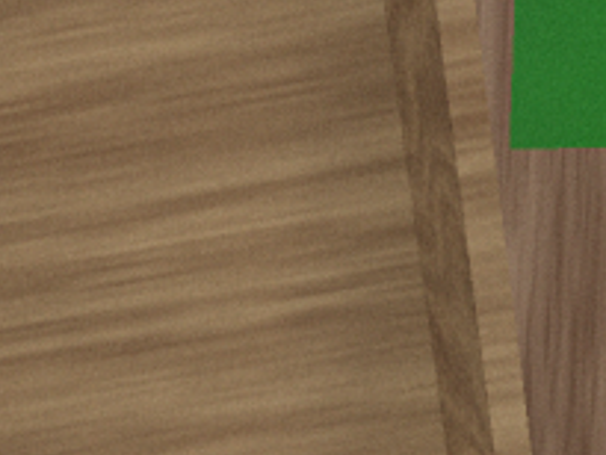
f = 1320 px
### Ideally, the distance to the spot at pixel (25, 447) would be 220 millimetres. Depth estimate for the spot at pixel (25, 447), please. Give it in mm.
213 millimetres

